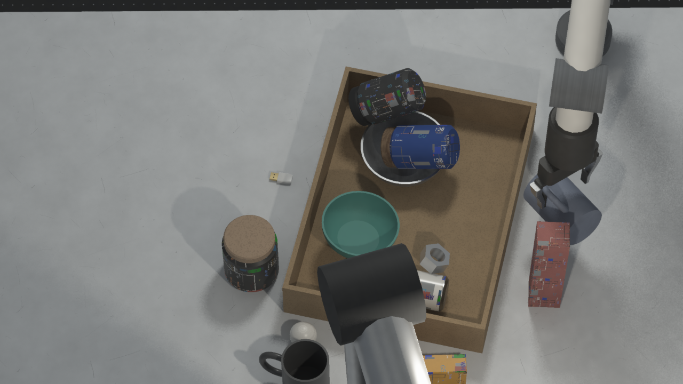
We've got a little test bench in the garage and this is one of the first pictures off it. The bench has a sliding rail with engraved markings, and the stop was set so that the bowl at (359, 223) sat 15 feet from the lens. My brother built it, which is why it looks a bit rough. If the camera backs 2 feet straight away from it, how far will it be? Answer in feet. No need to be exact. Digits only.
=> 17
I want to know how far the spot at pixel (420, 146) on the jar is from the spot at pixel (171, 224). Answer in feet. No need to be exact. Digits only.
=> 2
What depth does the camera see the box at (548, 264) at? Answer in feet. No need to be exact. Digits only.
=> 14
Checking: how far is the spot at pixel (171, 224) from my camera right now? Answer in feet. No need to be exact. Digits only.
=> 15
